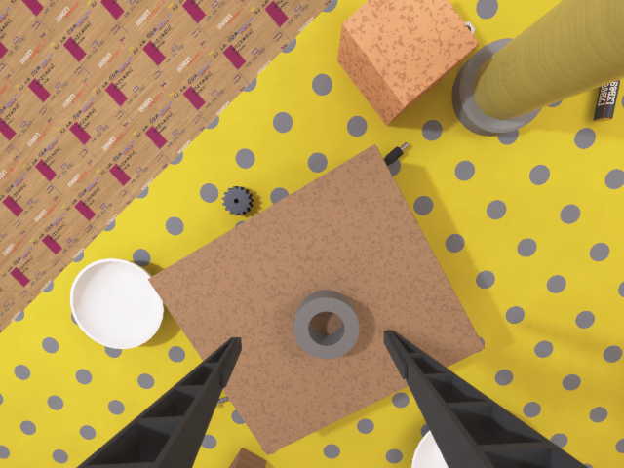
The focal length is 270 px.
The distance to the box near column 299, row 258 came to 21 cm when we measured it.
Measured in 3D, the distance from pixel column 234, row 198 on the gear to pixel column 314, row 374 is 17 cm.
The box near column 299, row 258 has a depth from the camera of 21 cm.
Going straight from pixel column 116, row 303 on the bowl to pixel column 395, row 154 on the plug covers 32 cm.
